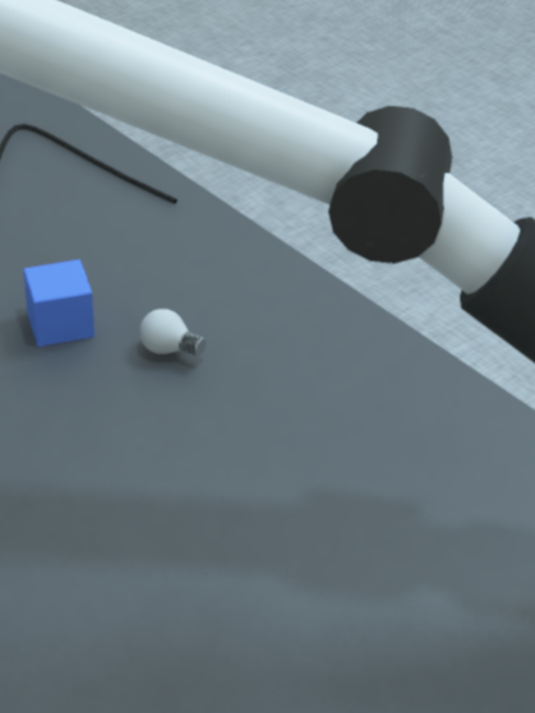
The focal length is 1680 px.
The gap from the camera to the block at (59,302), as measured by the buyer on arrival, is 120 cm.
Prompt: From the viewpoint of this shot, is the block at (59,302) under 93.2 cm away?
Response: No

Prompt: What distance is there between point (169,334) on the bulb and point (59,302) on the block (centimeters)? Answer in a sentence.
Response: It comes to 8.2 cm.

